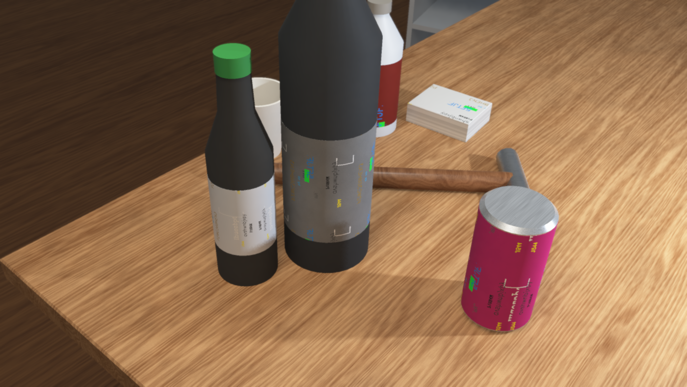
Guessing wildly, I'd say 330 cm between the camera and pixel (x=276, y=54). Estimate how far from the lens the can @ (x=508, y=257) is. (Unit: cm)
Approximately 54.2 cm.
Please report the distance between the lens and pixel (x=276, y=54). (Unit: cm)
Approximately 256.9 cm.
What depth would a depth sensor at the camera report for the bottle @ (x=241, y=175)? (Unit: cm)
Approximately 55.7 cm.
